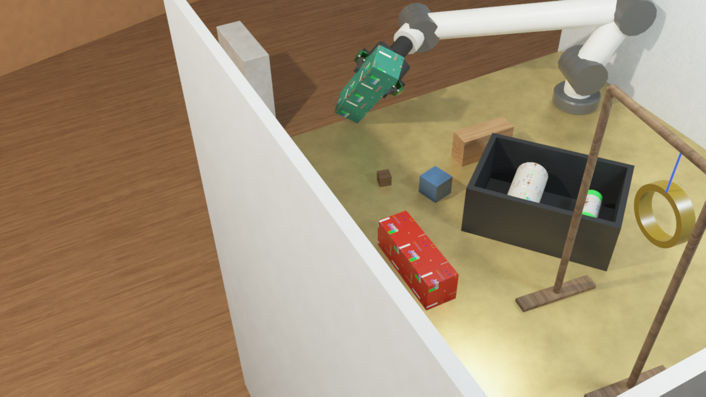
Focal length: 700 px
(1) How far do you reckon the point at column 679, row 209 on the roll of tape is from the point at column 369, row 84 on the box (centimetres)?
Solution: 81.8 centimetres.
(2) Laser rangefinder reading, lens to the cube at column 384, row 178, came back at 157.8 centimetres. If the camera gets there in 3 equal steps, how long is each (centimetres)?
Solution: 52.6 centimetres.
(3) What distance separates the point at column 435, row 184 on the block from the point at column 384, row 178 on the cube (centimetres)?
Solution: 12.2 centimetres.
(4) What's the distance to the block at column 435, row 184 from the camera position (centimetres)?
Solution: 152.7 centimetres.
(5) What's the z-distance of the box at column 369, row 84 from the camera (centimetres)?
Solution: 161.9 centimetres.
